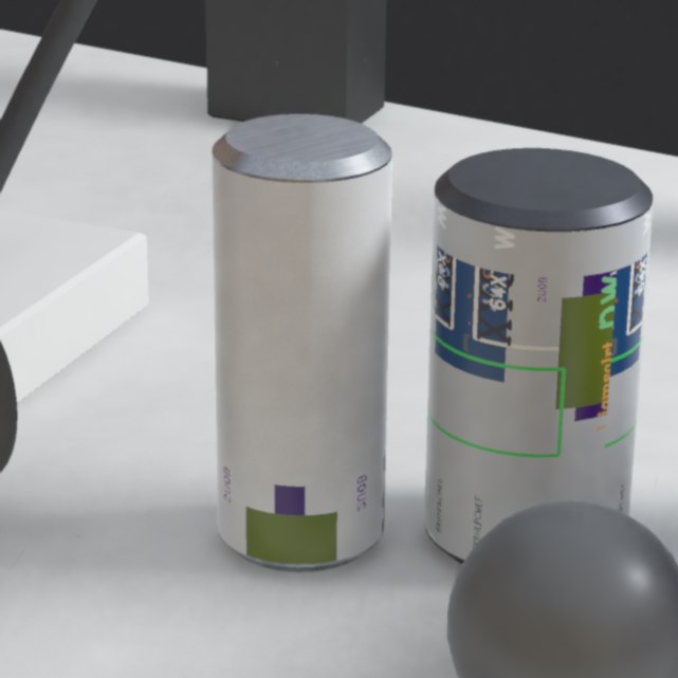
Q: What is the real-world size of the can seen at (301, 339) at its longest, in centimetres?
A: 14 cm
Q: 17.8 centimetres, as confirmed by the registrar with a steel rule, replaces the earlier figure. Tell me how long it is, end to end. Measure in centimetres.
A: 17.8 cm
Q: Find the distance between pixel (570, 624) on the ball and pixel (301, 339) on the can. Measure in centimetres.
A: 17.1 cm
